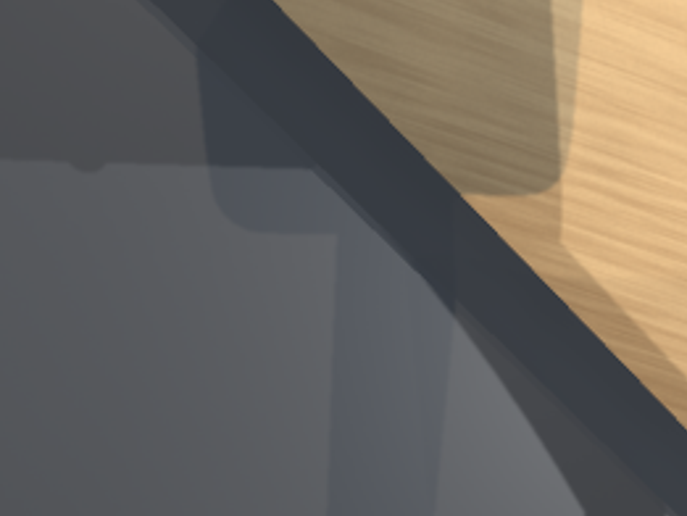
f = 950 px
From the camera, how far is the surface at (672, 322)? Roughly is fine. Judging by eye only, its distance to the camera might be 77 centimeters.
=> 16 centimeters
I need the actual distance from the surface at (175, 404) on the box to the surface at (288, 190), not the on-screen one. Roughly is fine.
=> 4 centimeters
